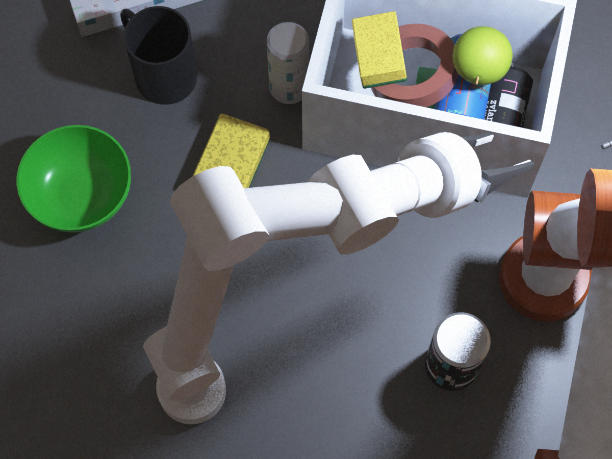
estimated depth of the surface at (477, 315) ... 64.5in
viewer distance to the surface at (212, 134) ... 66.8in
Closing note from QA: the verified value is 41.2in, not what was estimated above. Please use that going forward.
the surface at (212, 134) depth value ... 41.2in
